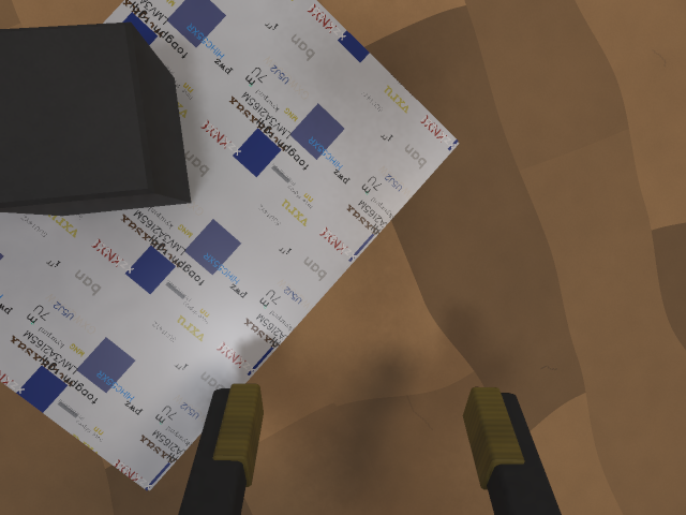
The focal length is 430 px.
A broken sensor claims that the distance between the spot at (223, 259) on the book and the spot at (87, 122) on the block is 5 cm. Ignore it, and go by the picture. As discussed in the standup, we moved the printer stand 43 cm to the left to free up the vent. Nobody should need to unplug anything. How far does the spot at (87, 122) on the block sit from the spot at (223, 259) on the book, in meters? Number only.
0.065
